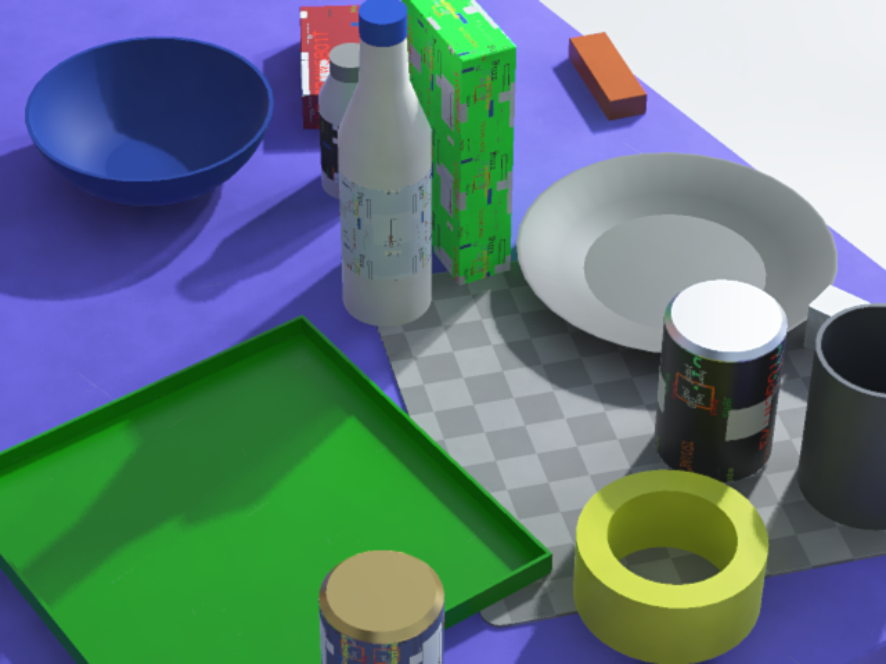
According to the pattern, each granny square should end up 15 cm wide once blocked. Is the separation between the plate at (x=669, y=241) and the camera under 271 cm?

yes

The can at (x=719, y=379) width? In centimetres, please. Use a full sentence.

The true width of the can at (x=719, y=379) is 7 cm.

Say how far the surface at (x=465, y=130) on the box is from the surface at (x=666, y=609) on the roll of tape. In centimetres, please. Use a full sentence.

The 3D distance between the surface at (x=465, y=130) on the box and the surface at (x=666, y=609) on the roll of tape comes to 37 cm.

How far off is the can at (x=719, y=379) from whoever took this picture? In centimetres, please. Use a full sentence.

Seen from the camera, the can at (x=719, y=379) lies at a depth of 143 cm.

